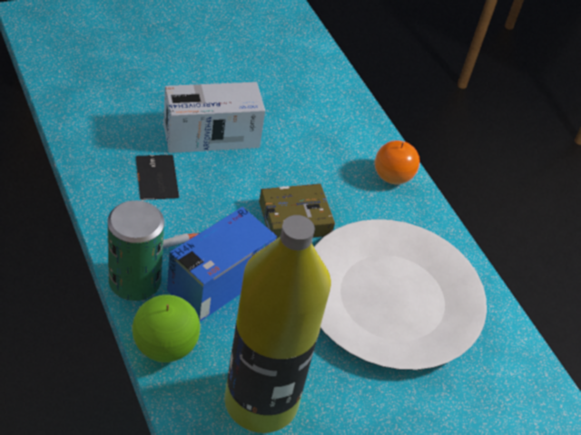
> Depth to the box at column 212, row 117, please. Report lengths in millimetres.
1314 millimetres
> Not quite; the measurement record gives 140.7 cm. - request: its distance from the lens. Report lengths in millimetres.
1407 millimetres
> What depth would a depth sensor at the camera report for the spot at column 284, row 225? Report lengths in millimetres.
931 millimetres
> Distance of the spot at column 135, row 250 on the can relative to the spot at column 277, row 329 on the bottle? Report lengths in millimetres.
268 millimetres
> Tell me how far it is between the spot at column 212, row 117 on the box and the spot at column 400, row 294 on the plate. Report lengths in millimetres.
387 millimetres
